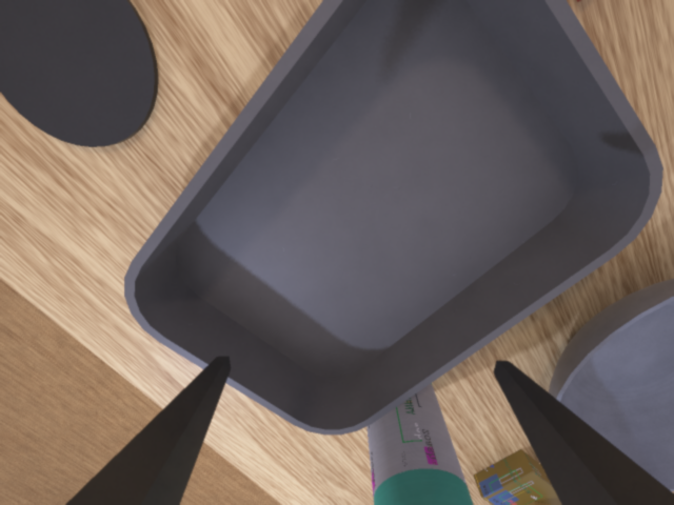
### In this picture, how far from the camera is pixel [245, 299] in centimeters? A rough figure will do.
Maybe 22 cm.

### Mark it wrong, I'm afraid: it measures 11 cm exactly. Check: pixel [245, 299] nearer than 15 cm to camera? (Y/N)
Y

